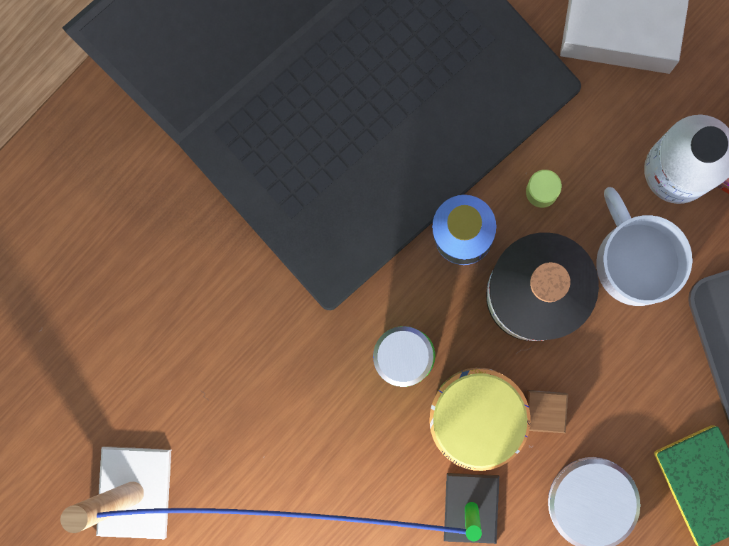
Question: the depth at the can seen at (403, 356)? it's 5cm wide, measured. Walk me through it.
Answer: Physical size = 5.0 cm (from the question)
Edges: (382, 377), (425, 334)
Size in pixels = √((425 − 382)² + (377 − 334)²) = 61 px
Focal length ≈ 1570 px
Depth = focal length × physical size / size in pixels = 1570 × 5.0 / 61 = 128.7 cm
